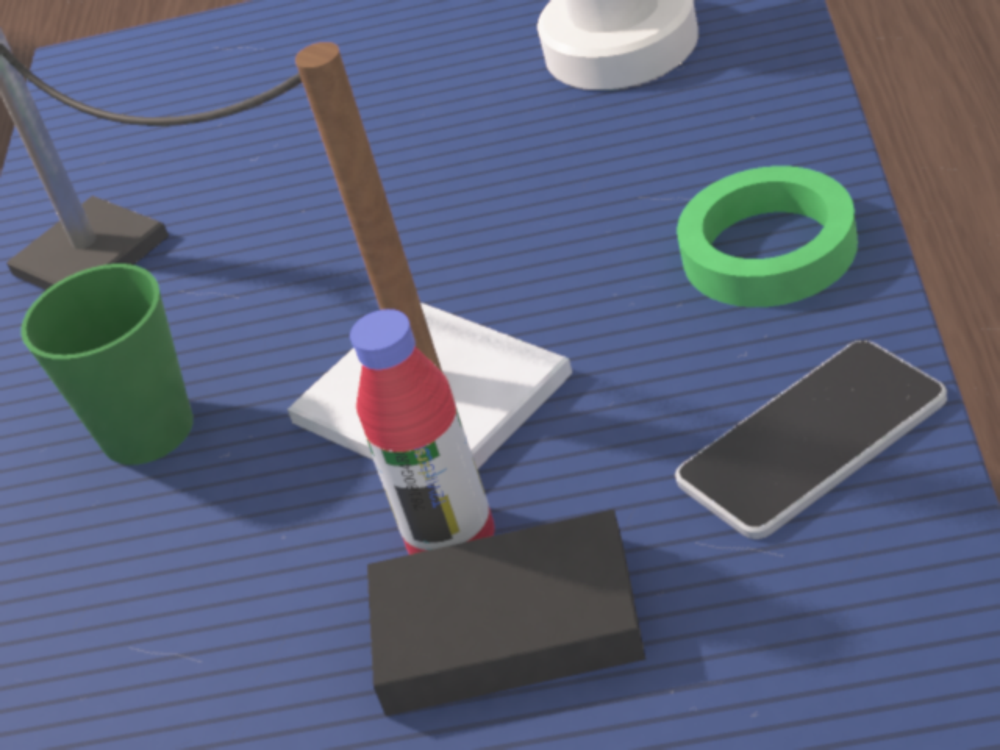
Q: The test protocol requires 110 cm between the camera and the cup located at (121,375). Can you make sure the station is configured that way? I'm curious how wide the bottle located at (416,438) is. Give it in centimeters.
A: 4.8
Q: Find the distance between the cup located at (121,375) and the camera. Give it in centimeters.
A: 107.6
